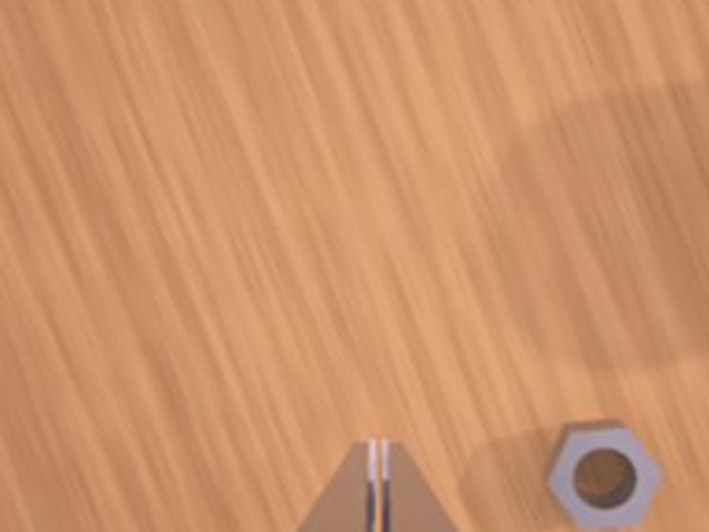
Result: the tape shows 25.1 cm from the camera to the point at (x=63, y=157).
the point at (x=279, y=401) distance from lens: 24.2 cm
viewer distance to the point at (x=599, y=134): 22.9 cm
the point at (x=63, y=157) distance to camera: 25.1 cm
